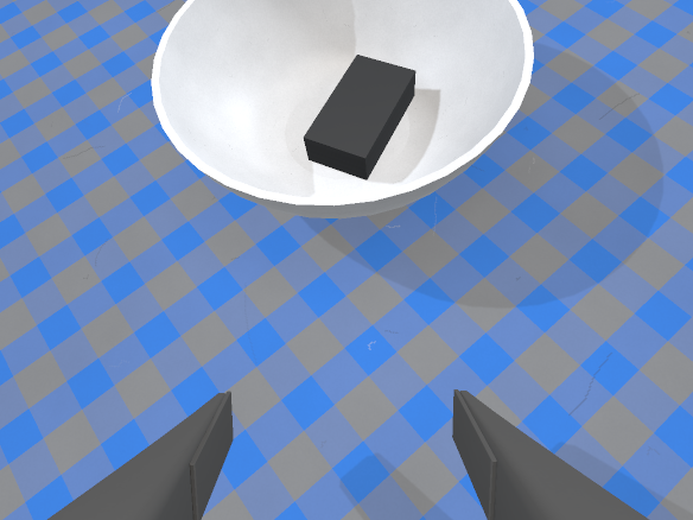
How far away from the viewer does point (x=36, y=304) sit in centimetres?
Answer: It's roughly 21 cm from the lens.
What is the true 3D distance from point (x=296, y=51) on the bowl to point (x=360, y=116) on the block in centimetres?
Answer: ~6 cm
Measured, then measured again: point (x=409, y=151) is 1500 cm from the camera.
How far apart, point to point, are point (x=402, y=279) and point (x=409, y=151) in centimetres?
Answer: About 6 cm.
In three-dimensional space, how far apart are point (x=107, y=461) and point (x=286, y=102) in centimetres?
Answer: Close to 17 cm.
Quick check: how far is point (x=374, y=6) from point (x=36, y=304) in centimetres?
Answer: 20 cm or so.
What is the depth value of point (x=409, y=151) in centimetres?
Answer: I think there's been a mix-up: it looks like 22 cm, not 1500 cm.
